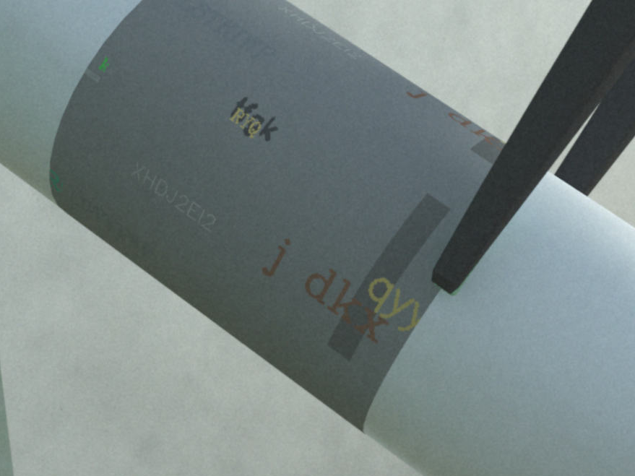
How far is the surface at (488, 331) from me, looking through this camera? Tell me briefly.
Looks like 0.194 metres.
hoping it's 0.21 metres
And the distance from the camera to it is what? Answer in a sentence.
Its depth is about 0.194 metres.
